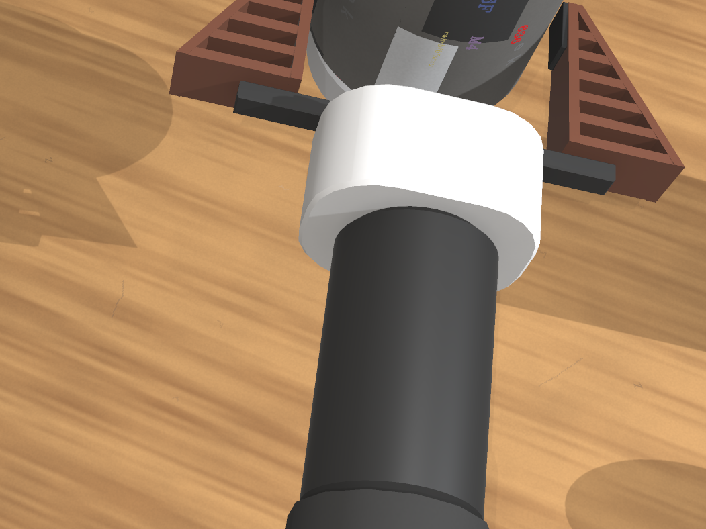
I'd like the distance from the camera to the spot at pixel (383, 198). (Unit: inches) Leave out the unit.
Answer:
12.8
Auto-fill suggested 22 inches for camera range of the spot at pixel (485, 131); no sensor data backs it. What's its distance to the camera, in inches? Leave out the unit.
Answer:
13.2
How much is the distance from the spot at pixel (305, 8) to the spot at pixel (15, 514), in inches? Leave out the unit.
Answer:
8
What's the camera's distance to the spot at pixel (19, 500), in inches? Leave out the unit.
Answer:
17.4
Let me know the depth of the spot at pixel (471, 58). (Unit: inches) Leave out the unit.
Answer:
14.8
